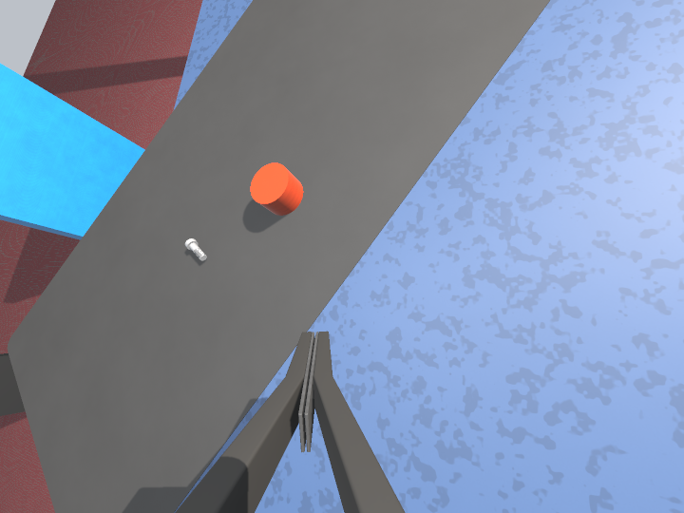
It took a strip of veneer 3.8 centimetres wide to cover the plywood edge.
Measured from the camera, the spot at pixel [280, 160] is 23.6 centimetres away.
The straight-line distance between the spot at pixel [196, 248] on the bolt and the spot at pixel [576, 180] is 26.7 centimetres.
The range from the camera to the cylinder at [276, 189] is 20.1 centimetres.
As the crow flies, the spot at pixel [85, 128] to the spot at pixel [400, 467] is 183.3 centimetres.
